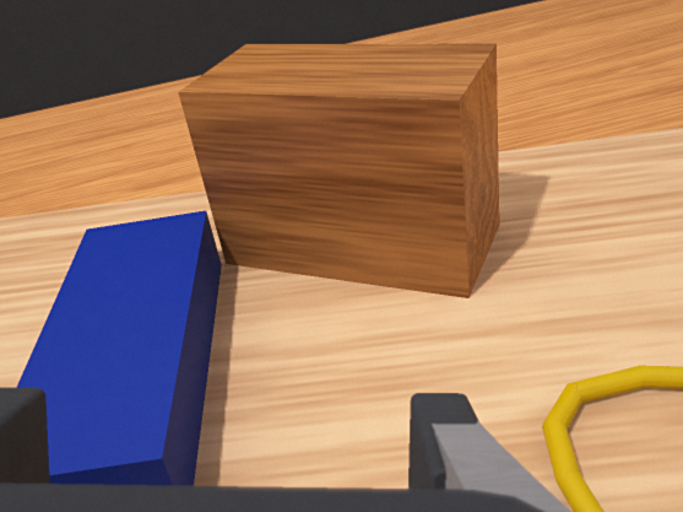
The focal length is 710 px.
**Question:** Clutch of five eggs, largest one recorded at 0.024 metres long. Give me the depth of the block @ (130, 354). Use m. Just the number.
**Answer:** 0.193

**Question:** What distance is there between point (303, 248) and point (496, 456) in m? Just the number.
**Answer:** 0.161

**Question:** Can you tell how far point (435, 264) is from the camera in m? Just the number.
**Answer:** 0.228

